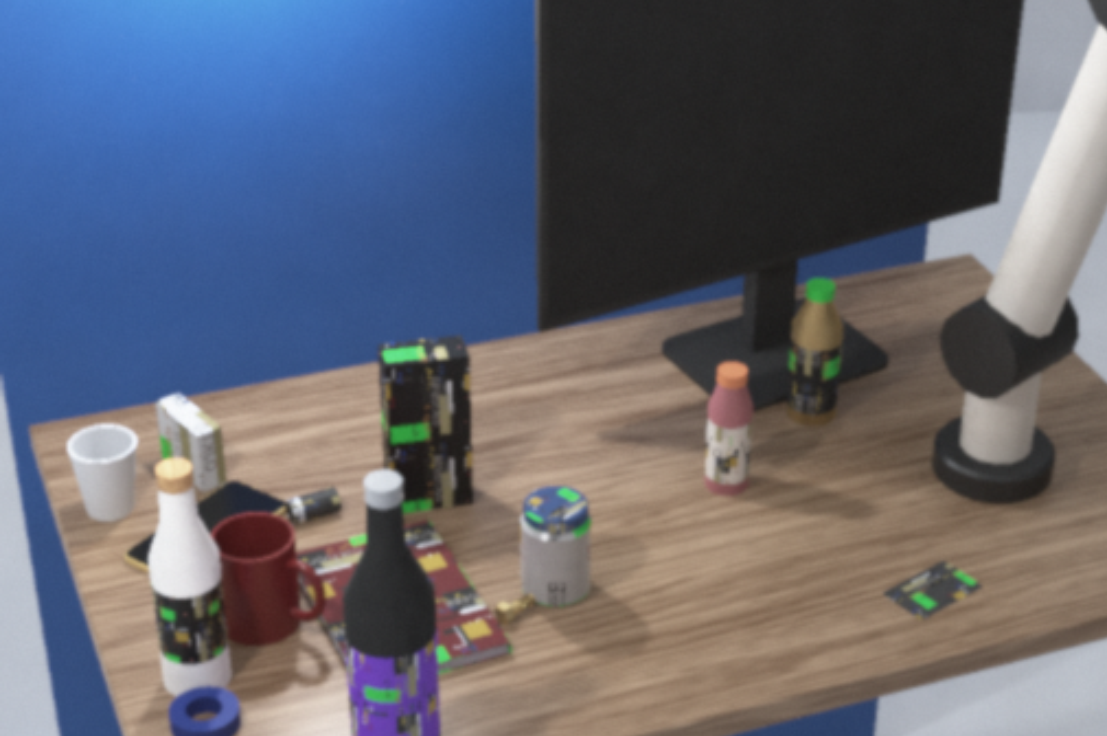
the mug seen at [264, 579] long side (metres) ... 0.12
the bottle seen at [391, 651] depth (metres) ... 1.82
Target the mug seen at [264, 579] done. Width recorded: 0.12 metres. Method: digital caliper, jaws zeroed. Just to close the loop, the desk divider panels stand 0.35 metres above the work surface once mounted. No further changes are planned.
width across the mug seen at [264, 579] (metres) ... 0.12
